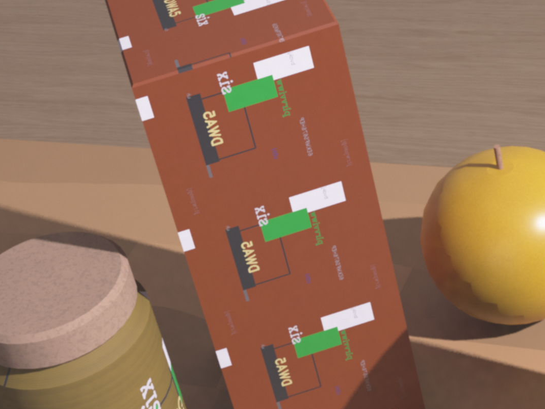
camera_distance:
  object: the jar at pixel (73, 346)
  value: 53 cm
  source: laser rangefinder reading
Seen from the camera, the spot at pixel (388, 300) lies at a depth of 57 cm.
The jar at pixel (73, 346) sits 53 cm from the camera.
